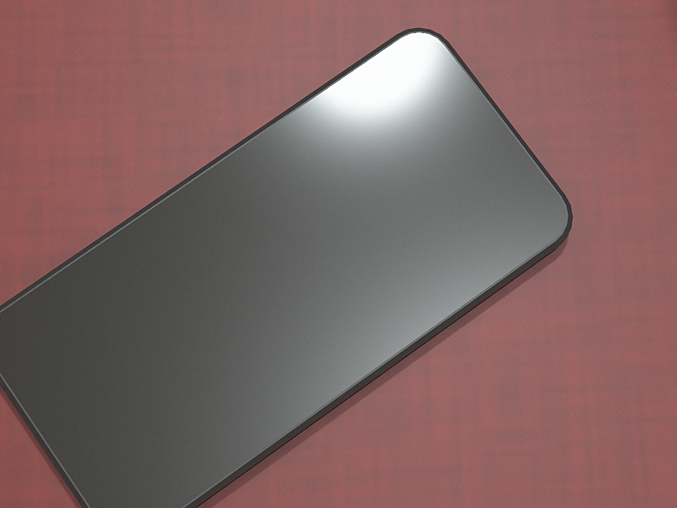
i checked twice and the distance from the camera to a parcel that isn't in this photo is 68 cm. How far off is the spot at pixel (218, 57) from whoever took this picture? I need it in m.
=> 0.359
